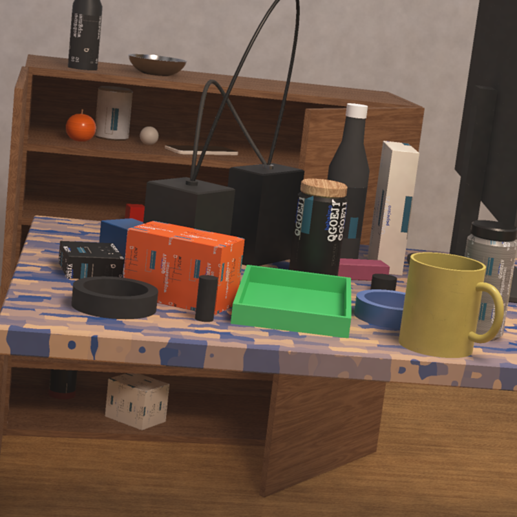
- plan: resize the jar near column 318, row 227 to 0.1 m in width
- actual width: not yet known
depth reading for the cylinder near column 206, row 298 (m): 1.45
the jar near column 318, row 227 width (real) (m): 0.07
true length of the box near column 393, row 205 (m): 0.17
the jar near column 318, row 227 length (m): 0.12
